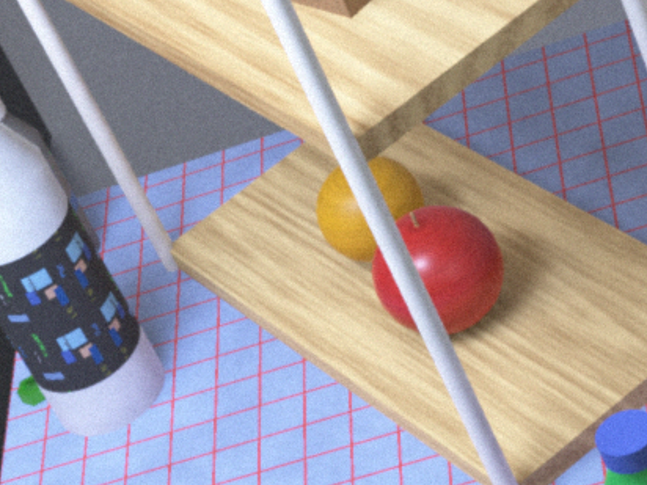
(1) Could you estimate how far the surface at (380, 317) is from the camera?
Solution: 1.6 metres
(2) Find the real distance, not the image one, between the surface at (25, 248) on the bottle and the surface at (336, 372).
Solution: 0.2 metres
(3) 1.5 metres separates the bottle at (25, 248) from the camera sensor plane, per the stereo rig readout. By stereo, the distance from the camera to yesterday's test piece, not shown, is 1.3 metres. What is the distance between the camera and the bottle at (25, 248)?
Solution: 1.5 metres
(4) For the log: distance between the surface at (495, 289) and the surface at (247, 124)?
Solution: 1.8 metres
